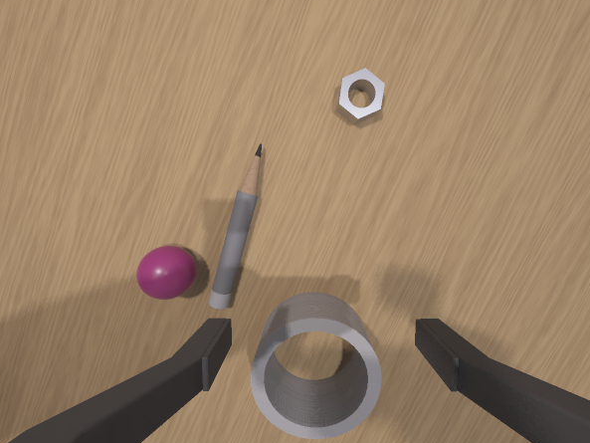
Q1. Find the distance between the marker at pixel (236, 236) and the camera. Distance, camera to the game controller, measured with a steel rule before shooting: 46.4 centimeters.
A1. 20.1 centimeters

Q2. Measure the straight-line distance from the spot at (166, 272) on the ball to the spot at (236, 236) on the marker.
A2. 5.6 centimeters

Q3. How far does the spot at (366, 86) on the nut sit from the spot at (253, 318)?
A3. 21.9 centimeters

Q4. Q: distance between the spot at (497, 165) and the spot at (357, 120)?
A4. 12.6 centimeters

